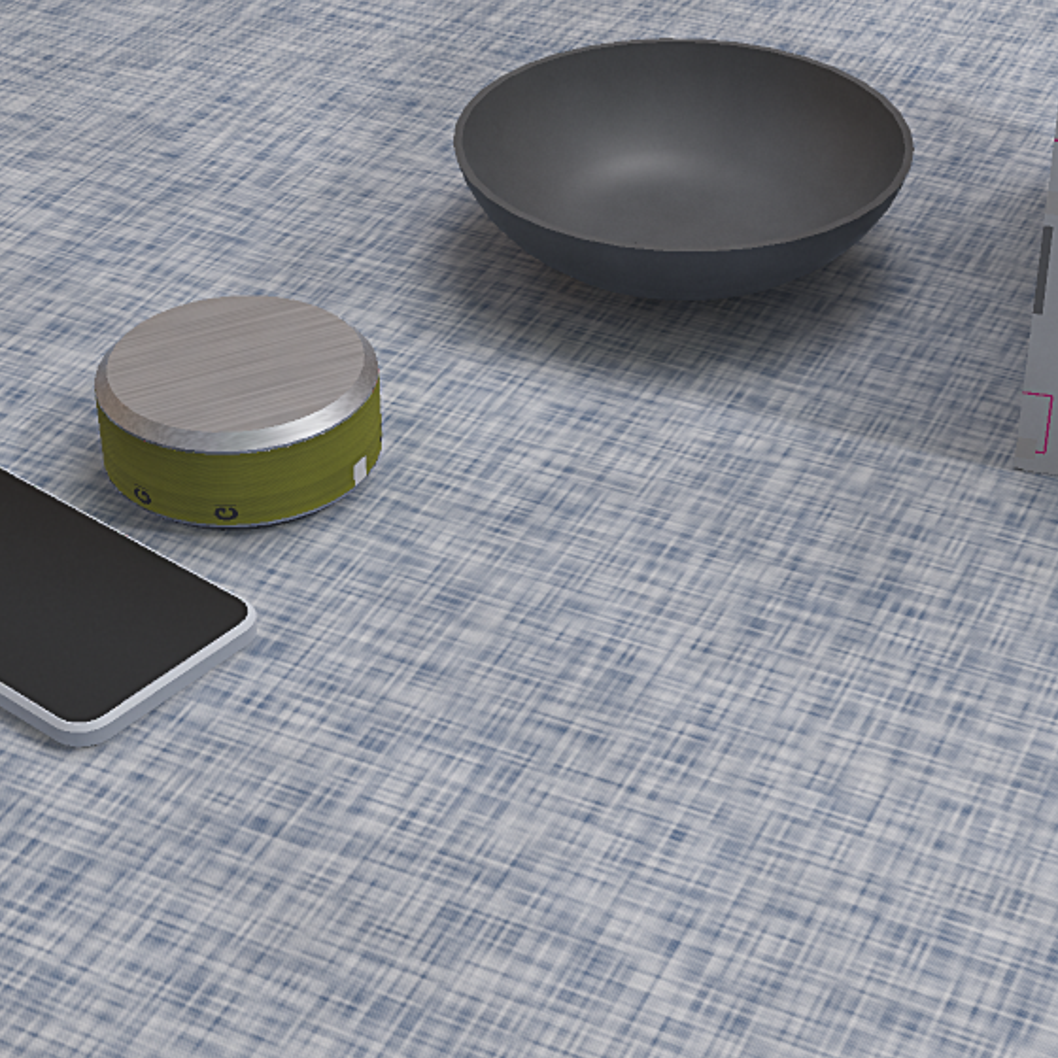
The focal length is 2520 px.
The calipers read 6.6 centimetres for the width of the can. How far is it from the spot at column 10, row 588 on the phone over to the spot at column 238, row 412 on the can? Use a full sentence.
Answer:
Measured in 3D, the distance from the spot at column 10, row 588 on the phone to the spot at column 238, row 412 on the can is 6.7 centimetres.
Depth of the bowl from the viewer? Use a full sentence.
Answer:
Relative to the camera, the bowl sits at a depth of 74.4 centimetres.
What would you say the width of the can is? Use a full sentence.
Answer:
The physical width of the can comes out to 6.6 centimetres.
